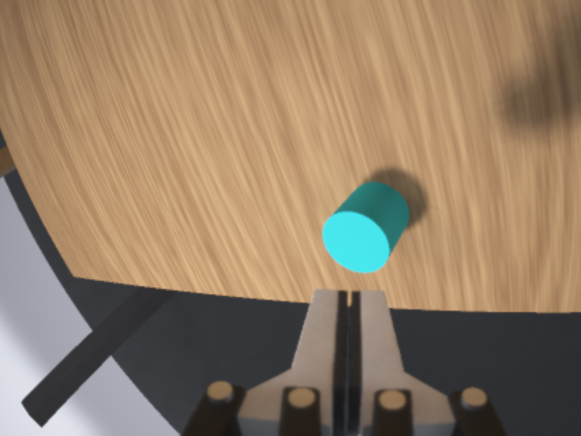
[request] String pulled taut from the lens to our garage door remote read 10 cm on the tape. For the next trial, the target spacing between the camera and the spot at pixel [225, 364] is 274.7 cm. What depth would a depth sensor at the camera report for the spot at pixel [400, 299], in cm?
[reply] 23 cm from the camera.
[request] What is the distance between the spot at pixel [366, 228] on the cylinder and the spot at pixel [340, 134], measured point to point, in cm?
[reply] It's about 5.4 cm.
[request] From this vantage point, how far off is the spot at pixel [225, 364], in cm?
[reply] Looks like 240.4 cm.
